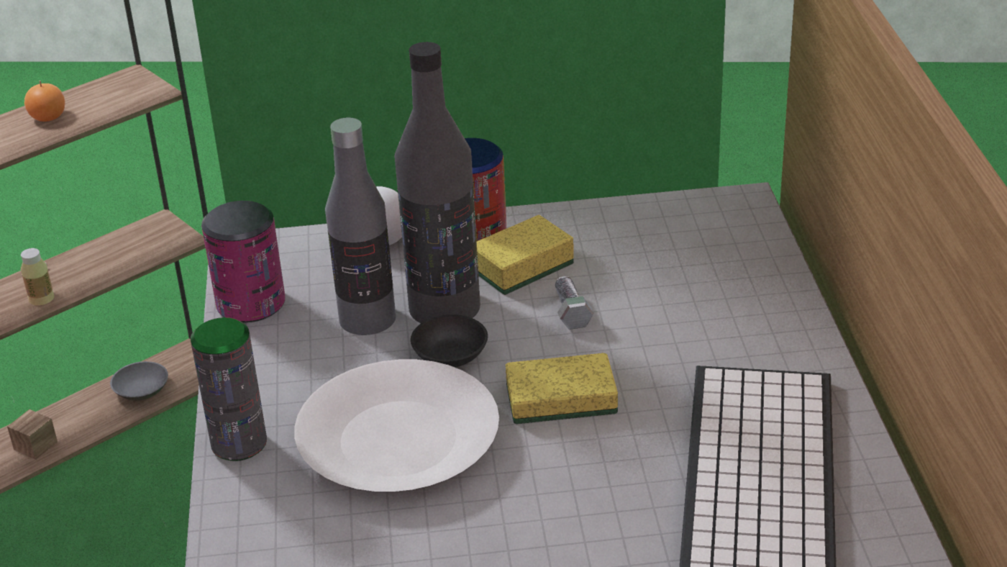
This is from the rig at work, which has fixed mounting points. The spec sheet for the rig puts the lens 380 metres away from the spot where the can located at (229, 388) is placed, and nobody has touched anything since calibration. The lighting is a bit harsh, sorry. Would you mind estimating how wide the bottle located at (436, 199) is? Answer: 0.07 metres wide.
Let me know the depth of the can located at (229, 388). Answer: 380 metres can't be right. It looks like about 1.43 metres.
